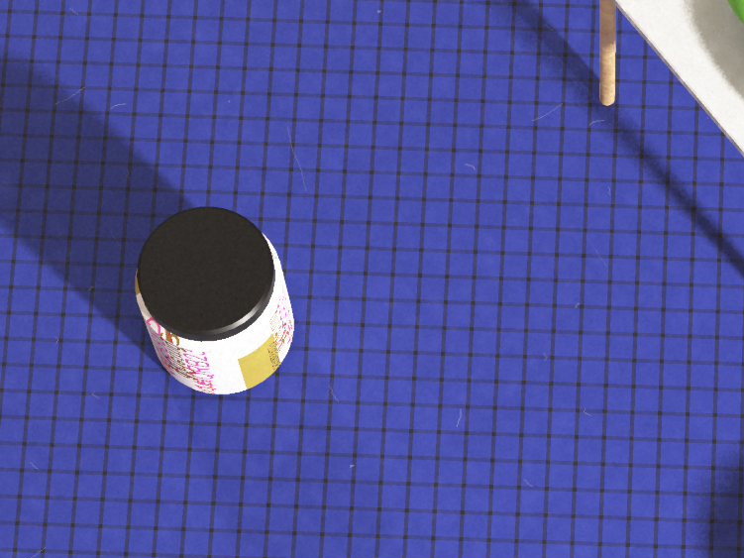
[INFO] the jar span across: 0.08 metres
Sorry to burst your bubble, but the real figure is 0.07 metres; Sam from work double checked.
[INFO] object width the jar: 0.07 metres
